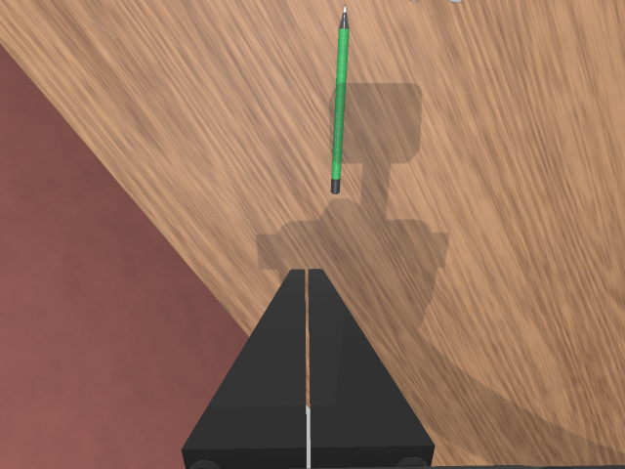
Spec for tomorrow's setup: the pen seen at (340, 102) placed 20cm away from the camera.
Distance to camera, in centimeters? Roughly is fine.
37

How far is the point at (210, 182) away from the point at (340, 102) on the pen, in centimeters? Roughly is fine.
12

